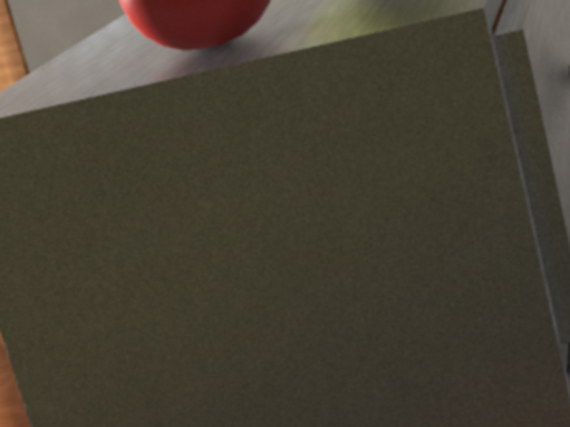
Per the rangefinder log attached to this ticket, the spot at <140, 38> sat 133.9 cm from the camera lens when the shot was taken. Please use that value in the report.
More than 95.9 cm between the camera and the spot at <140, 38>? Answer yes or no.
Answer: Yes
